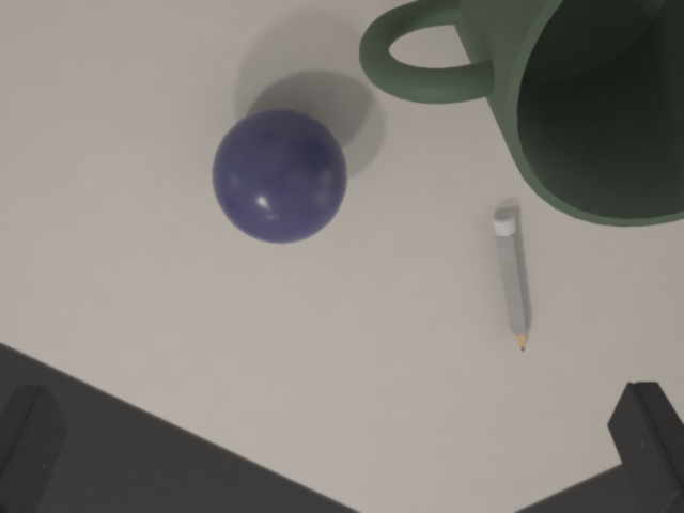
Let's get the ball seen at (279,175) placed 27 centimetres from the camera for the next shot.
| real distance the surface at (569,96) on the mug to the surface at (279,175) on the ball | 12 centimetres |
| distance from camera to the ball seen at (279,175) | 23 centimetres |
